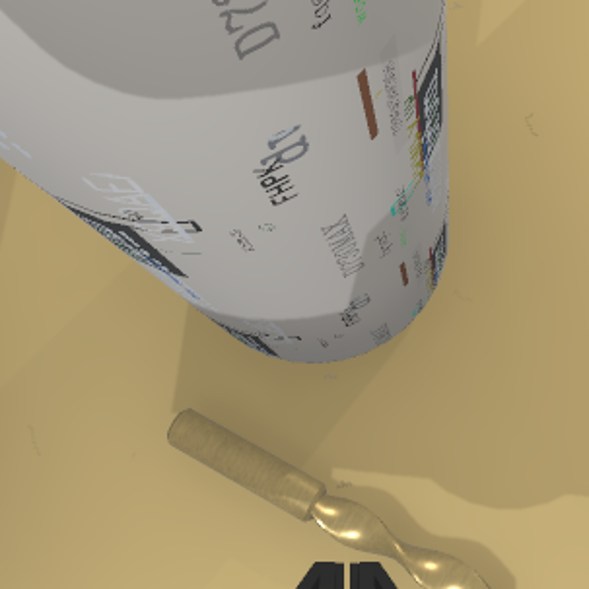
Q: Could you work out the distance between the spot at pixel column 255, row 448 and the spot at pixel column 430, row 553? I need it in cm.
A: roughly 3.7 centimeters
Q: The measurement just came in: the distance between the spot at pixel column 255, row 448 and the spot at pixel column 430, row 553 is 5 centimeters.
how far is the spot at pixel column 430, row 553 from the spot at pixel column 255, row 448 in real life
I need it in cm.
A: 5 centimeters
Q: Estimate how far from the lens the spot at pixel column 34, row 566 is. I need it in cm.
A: roughly 21.3 centimeters
